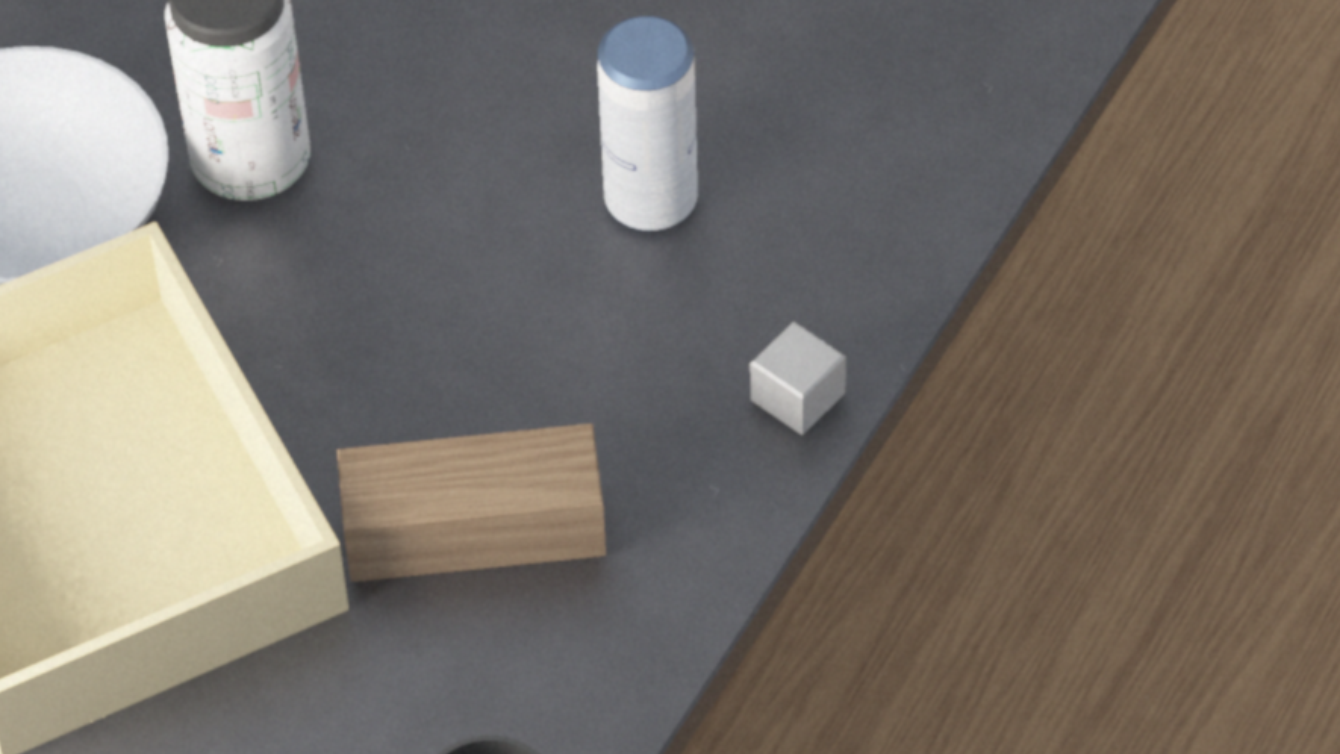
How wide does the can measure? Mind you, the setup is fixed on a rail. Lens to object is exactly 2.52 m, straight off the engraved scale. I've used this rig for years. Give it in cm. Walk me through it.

Distance from the camera = 252.0 cm (as stated)
Edges: (601, 124), (693, 122)
Size in pixels = √((693 - 601)² + (124 - 122)²) = 92 px
Focal length ≈ 4540 px
Physical size = distance from the camera · size in pixels / focal length = 252.0 · 92 / 4540 = 5.1 cm
